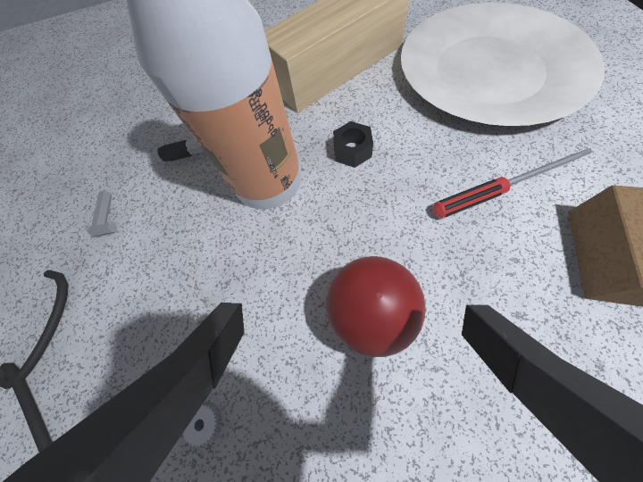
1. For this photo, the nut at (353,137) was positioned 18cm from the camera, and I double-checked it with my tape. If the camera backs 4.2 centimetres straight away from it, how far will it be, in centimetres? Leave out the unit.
22.2
